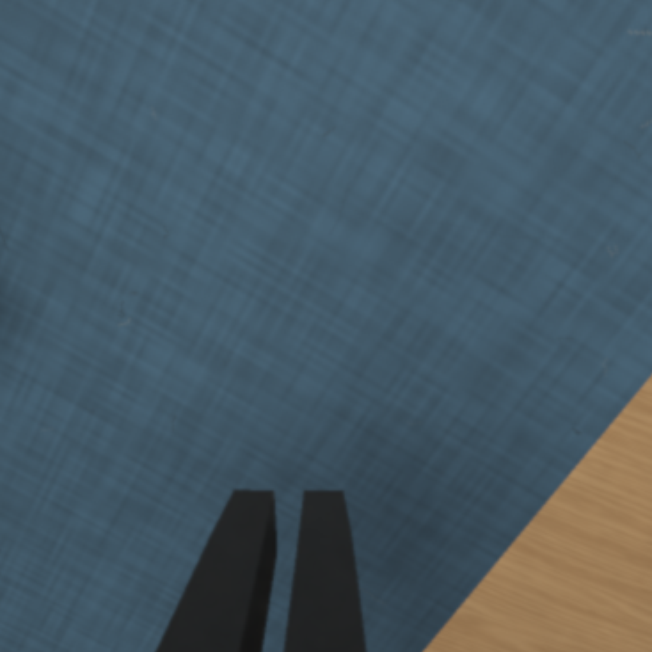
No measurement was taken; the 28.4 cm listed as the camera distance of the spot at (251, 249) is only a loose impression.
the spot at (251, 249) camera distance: 13.7 cm
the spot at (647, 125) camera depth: 11.9 cm
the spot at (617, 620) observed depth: 112.2 cm
